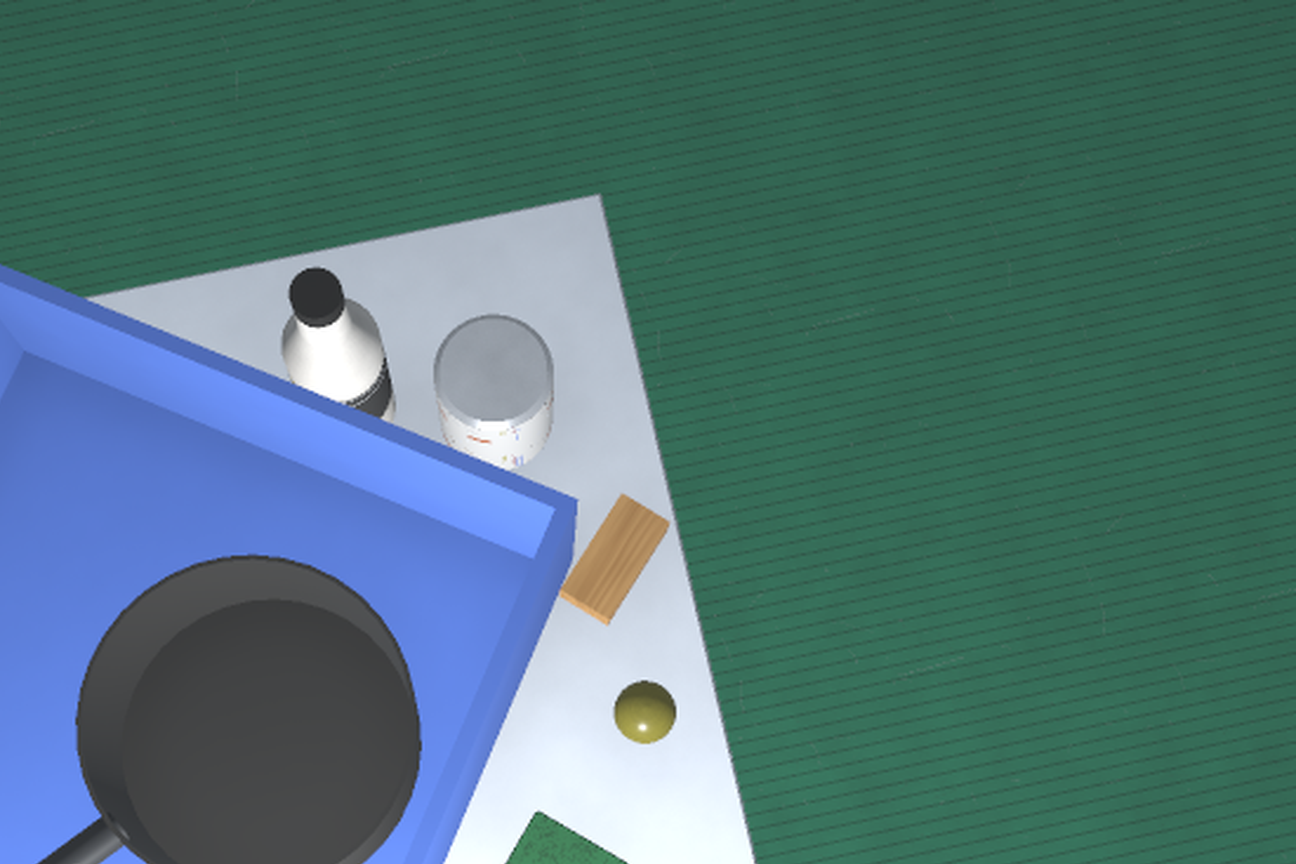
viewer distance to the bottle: 1.2 metres.
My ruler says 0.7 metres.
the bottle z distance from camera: 0.7 metres.
